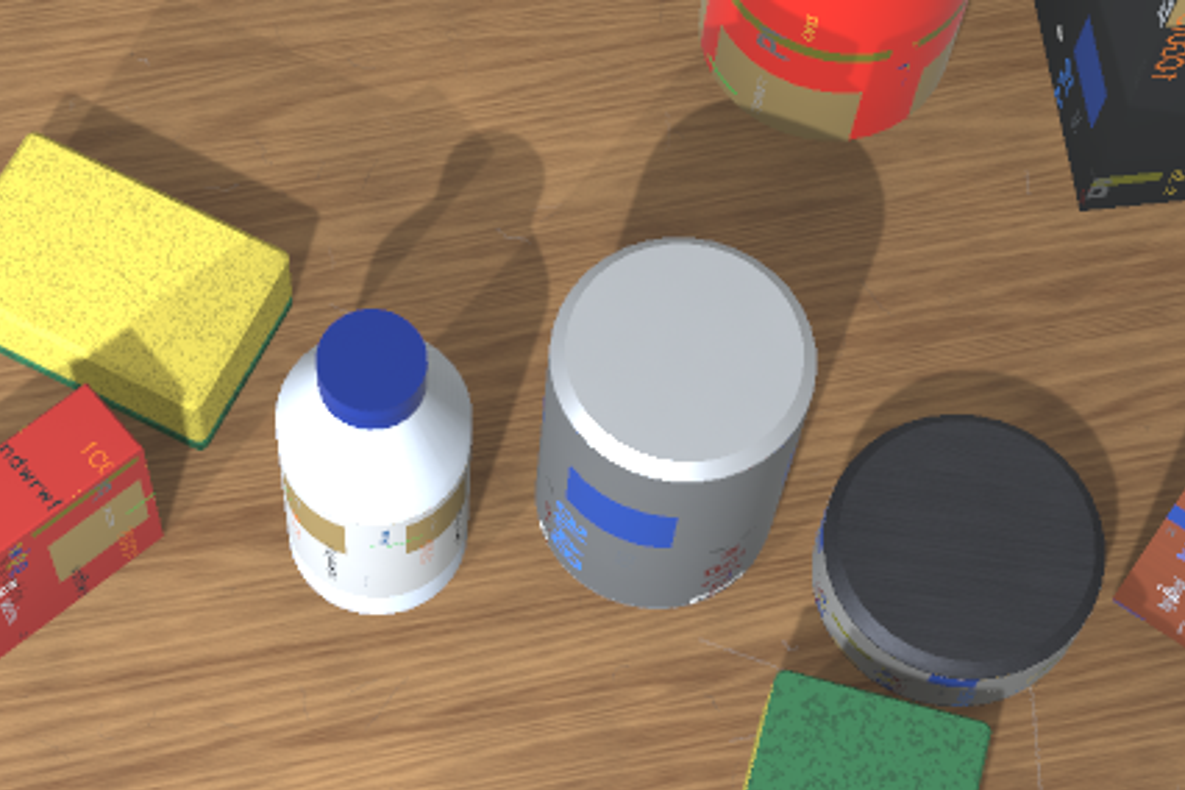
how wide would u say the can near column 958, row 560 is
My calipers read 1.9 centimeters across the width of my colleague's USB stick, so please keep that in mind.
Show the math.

Depth ≈ 85.1 cm
Edges: (832, 498), (1083, 623)
Size in the image = √((1083 - 832)² + (623 - 498)²) = 280 px
Focal length ≈ 2860 px
Actual size = depth · size in the image / focal length = 85.1 · 280 / 2860 = 8.3 cm
